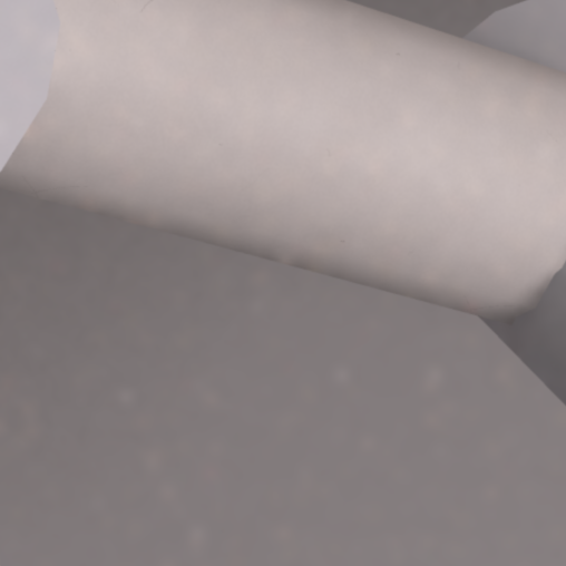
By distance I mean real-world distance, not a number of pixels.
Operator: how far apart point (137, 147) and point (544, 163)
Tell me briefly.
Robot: ~11.7 cm
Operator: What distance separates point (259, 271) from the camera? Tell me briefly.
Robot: Somewhere near 123.7 cm.
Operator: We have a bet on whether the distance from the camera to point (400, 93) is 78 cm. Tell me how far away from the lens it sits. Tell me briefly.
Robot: I'd say 78.1 cm.
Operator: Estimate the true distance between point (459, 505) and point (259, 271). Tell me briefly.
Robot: Roughly 14.6 cm in a straight line.
